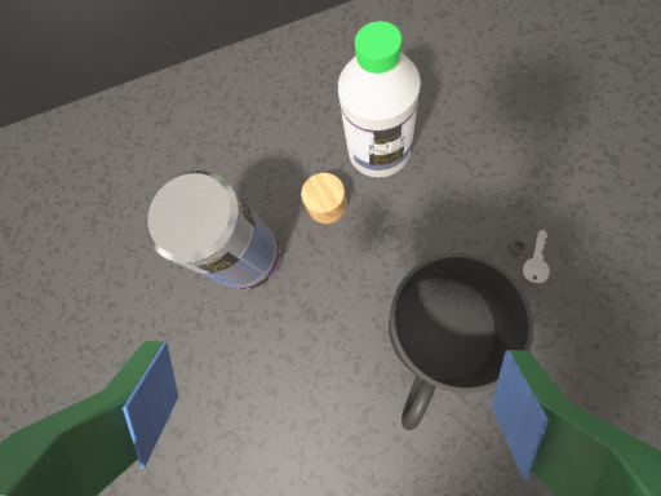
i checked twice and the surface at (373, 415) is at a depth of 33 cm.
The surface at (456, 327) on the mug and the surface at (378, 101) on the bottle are 19.5 cm apart.
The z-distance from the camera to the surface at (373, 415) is 33 cm.
